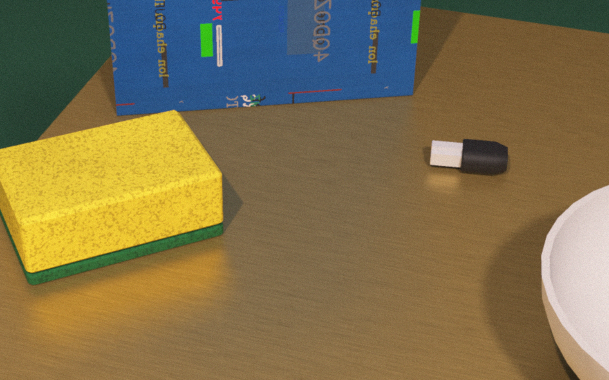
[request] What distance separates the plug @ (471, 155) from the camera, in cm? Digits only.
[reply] 56.4
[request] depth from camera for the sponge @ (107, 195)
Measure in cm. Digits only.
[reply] 49.1
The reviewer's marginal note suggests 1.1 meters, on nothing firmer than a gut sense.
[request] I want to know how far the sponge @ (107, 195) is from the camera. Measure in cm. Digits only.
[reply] 49.1
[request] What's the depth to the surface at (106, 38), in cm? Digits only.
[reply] 200.2
